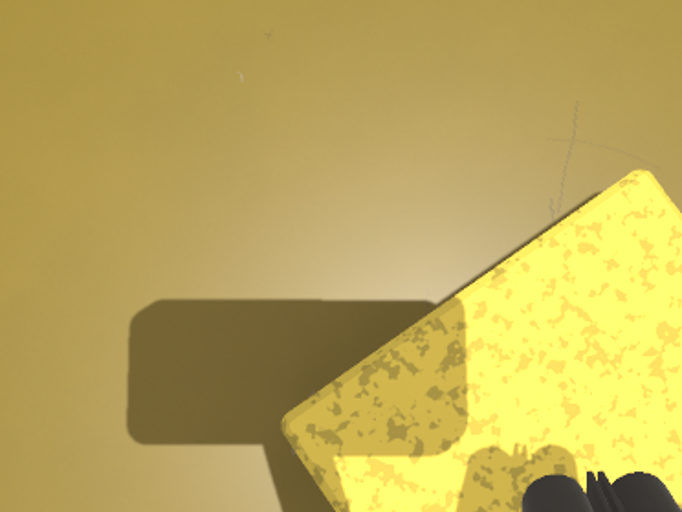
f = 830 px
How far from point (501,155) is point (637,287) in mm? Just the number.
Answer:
55
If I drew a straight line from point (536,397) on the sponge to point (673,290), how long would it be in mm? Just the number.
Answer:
39
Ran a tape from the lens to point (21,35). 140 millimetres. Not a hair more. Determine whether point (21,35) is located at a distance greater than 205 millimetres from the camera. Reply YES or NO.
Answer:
NO.
